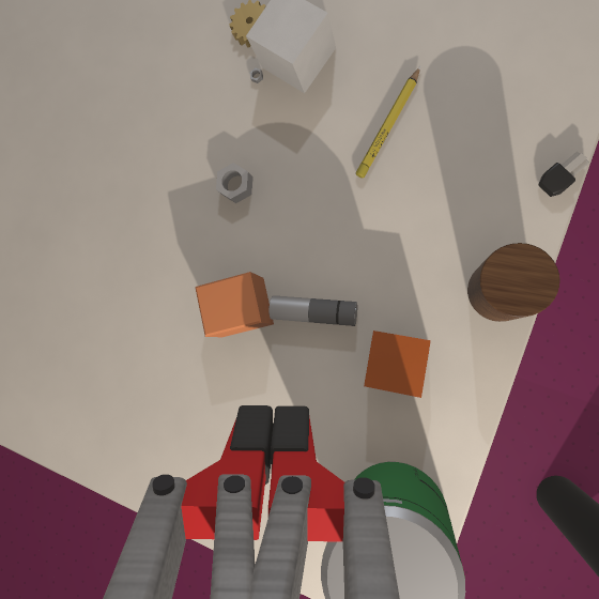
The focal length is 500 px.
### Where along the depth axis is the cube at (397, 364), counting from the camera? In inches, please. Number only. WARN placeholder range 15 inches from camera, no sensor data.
13.2

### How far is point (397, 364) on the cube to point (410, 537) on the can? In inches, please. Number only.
4.4

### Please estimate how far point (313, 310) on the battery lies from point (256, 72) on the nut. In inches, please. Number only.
8.1

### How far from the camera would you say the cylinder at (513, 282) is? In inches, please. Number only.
11.8

